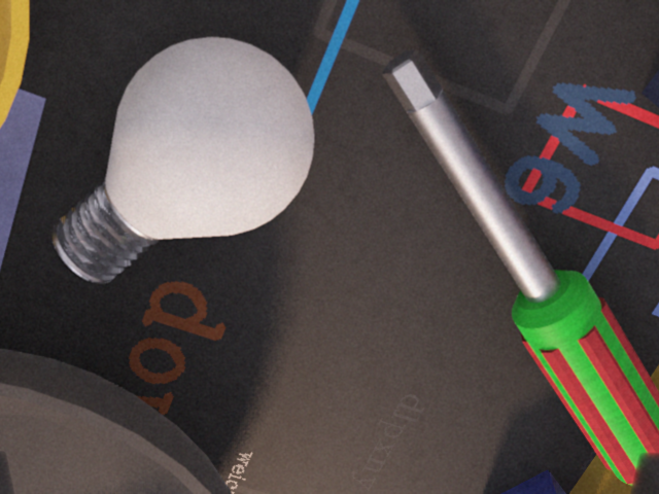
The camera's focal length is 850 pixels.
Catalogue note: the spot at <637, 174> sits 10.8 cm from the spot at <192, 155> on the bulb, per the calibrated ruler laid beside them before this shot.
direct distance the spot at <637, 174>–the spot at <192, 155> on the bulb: 10.8 cm
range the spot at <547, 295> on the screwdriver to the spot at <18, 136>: 12.7 cm
